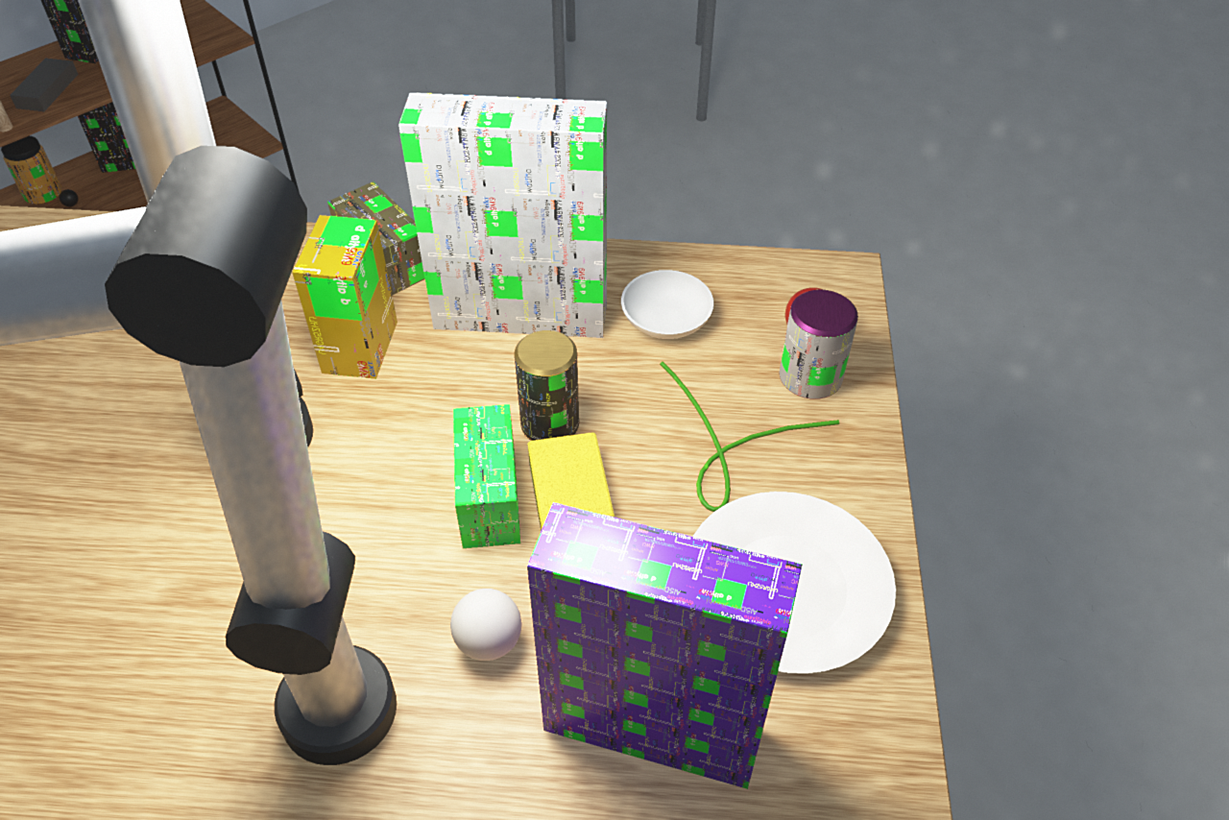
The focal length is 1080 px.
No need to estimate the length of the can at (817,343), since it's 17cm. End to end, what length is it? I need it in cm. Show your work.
Actual size: about 17.0 cm (your figure)
Answer: 17.0 cm
